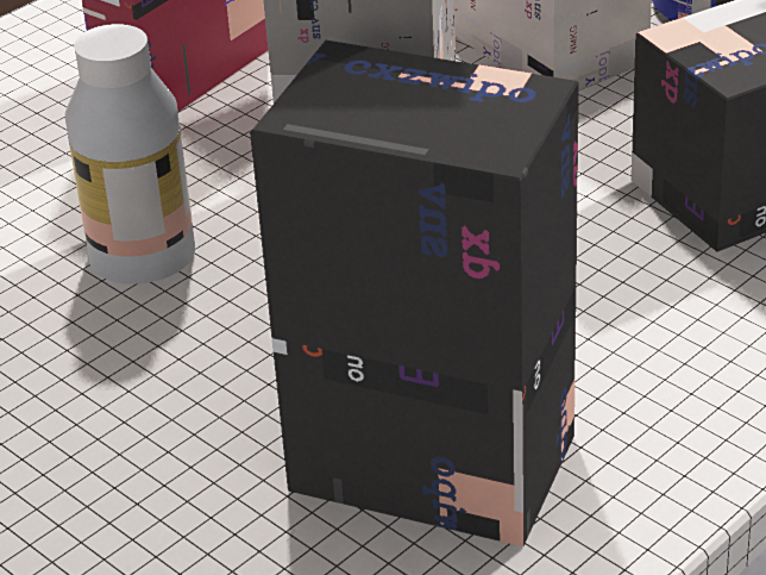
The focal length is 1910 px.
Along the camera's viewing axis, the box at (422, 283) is 64.5cm out.
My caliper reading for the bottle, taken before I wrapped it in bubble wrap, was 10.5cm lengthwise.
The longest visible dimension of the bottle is 10.5cm.
